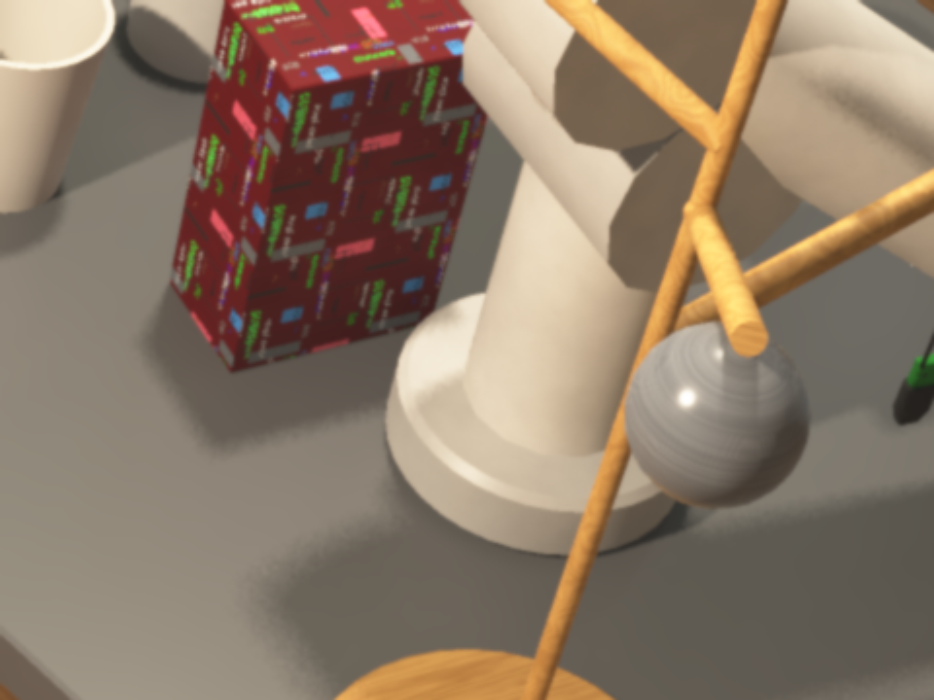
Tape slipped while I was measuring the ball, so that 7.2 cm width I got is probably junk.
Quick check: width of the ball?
5.5 cm.

